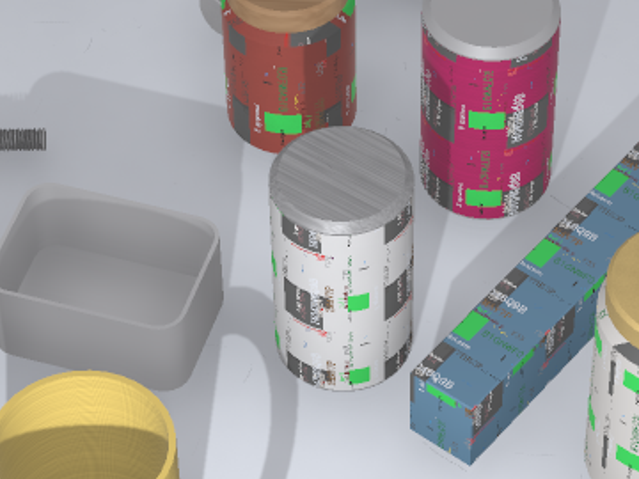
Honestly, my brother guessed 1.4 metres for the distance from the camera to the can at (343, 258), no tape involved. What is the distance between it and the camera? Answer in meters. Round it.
1.3 metres
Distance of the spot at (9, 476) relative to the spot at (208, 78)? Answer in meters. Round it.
0.3 metres
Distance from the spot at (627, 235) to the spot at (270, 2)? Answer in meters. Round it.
0.2 metres
